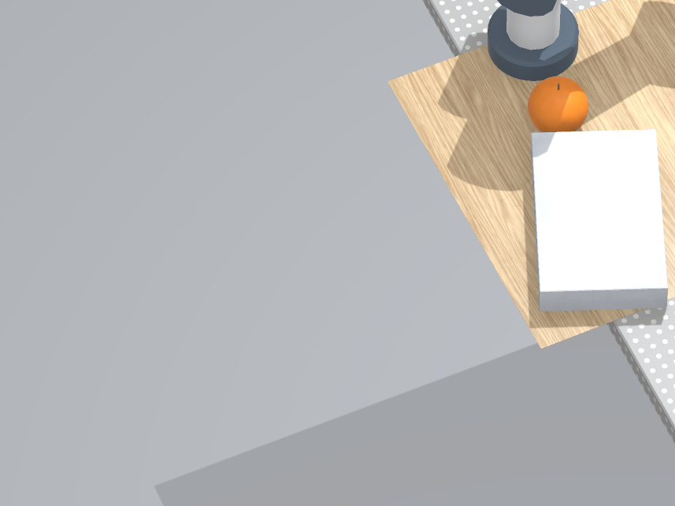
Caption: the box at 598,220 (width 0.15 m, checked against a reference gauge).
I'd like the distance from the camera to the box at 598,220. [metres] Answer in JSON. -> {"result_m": 4.77}
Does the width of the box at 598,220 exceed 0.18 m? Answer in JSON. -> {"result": false}
